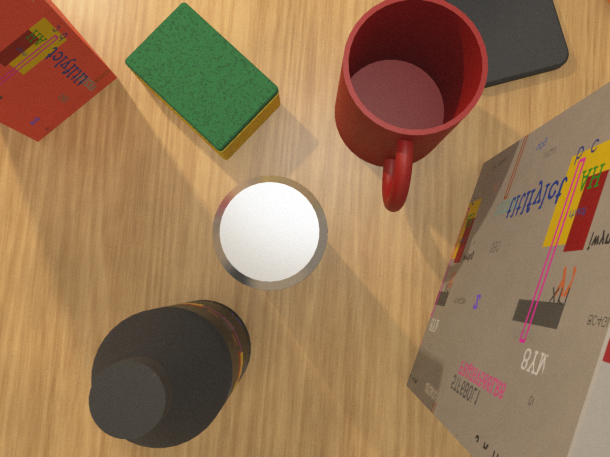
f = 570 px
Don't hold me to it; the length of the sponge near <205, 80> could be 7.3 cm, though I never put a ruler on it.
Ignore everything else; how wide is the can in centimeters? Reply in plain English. Measured across, the can comes to 5.2 centimetres.
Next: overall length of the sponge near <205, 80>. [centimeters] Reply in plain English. The overall length of the sponge near <205, 80> works out to 9.1 centimetres.
